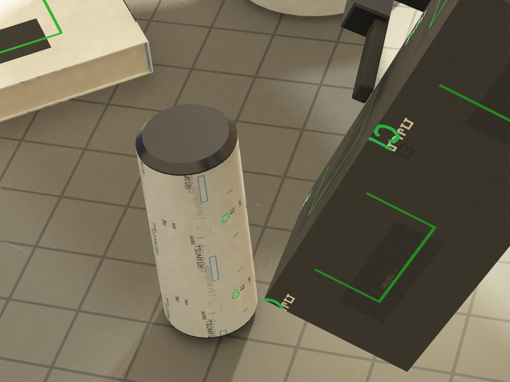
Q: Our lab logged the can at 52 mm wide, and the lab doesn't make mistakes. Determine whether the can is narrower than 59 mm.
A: yes
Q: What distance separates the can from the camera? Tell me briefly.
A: It's 937 mm away.
